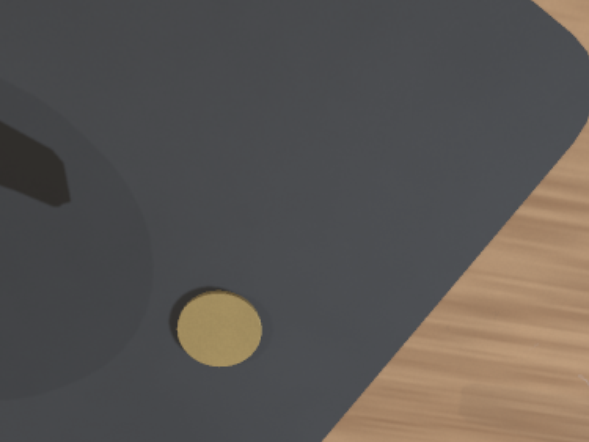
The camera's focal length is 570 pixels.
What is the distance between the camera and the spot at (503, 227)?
~15.2 cm
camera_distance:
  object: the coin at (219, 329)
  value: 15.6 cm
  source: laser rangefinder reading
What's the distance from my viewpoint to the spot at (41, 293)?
~15.2 cm
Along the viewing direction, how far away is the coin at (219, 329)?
15.6 cm
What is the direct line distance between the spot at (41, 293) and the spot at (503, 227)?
~12.5 cm
